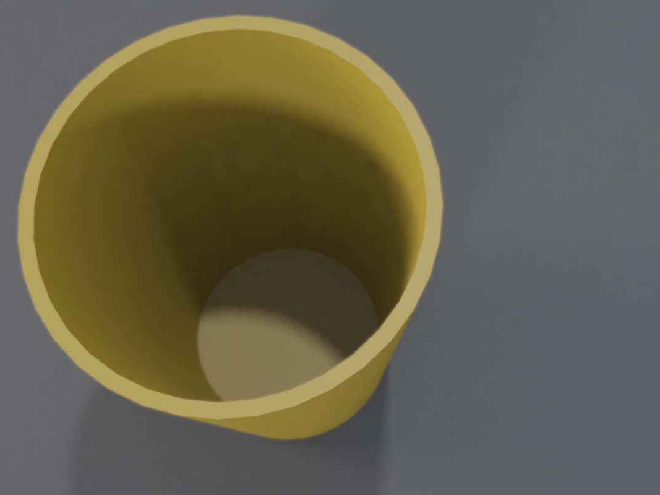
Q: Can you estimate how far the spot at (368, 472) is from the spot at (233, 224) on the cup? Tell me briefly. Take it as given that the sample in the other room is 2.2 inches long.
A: 3 inches
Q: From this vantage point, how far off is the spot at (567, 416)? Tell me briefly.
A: The depth is 11.9 inches.
